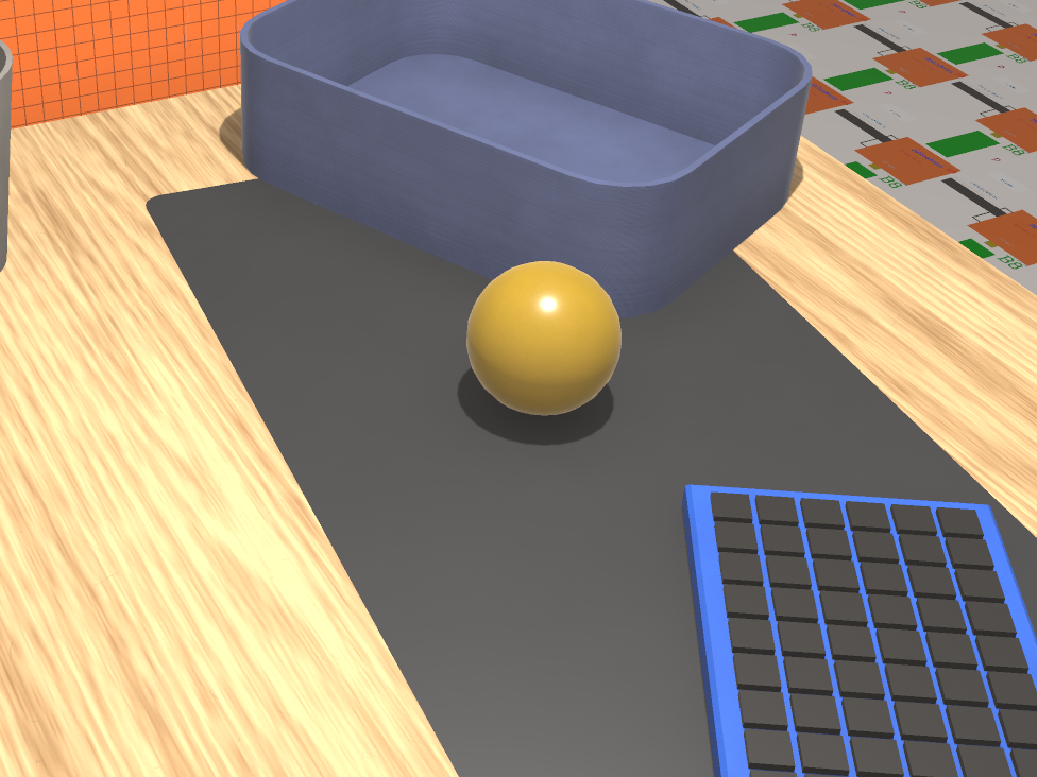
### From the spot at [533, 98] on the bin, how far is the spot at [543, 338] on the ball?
About 0.343 metres.

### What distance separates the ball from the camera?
About 0.735 metres.

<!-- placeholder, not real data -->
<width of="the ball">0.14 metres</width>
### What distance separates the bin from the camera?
About 1.041 metres.

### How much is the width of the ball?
About 0.069 metres.

